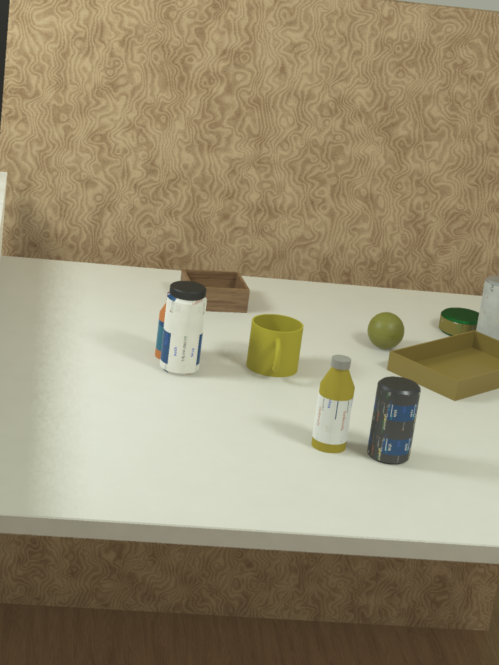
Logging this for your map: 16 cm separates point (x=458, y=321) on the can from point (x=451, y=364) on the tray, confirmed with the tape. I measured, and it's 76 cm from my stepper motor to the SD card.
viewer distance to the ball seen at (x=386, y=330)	304 cm
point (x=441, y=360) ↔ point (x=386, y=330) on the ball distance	11 cm
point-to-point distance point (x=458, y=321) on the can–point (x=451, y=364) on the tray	16 cm
